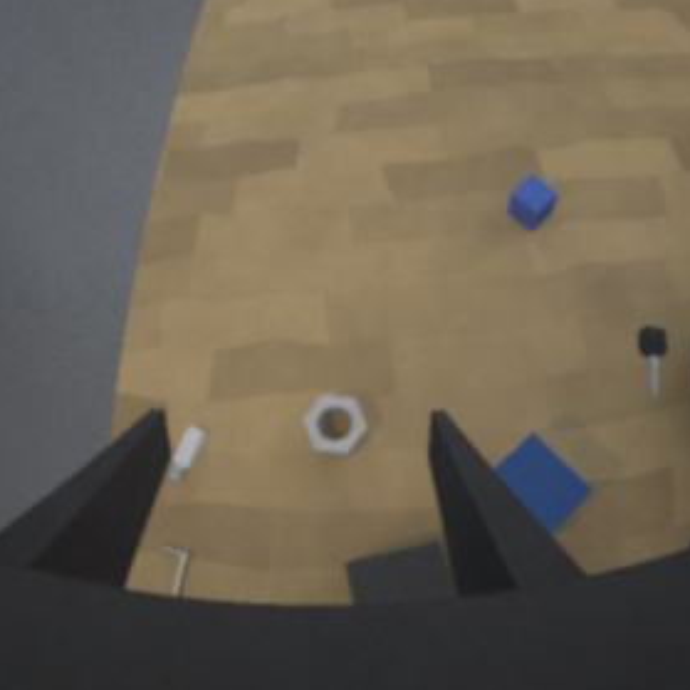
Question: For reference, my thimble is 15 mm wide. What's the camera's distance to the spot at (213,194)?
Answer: 475 mm.

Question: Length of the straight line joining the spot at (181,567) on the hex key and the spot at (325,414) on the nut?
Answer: 155 mm.

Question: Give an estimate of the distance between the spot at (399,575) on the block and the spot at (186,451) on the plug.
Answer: 178 mm.

